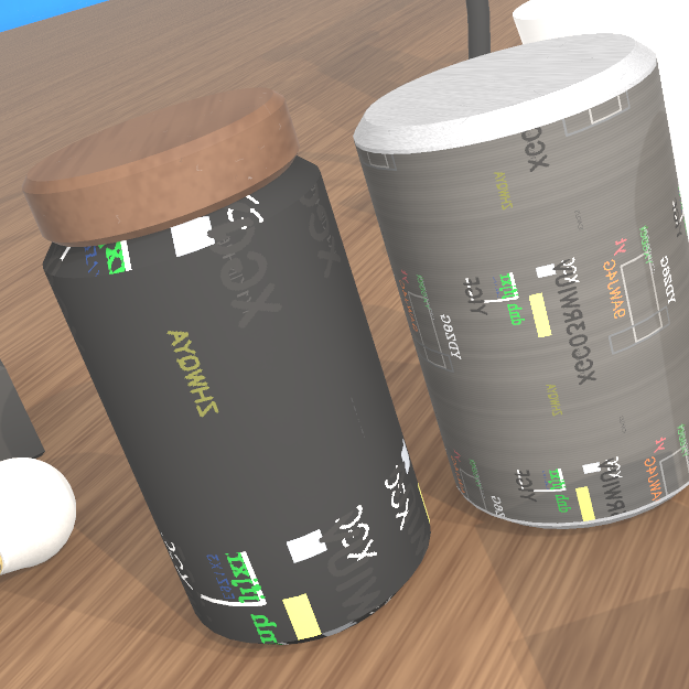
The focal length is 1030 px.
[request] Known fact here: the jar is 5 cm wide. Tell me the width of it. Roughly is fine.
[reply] 5 cm
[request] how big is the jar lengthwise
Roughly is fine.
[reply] approximately 10 cm
